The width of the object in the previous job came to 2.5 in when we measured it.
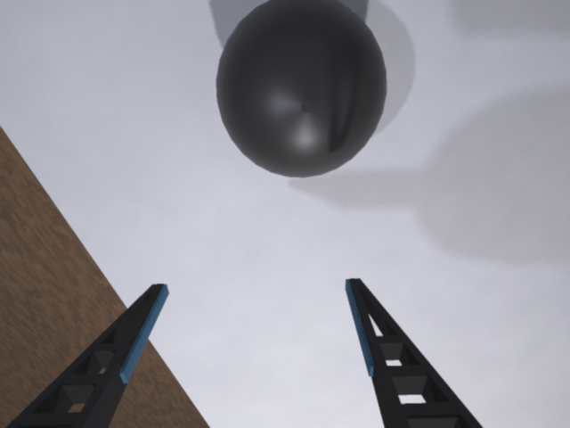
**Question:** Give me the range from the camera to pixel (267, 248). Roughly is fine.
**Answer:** Maybe 8 in.

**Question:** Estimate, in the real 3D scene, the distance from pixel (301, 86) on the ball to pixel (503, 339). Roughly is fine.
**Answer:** It's about 11 in.

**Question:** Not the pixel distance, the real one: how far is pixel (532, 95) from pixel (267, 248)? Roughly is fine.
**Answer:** 7 in or so.

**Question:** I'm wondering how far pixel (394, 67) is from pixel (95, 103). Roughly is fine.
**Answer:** That's roughly 6 in.

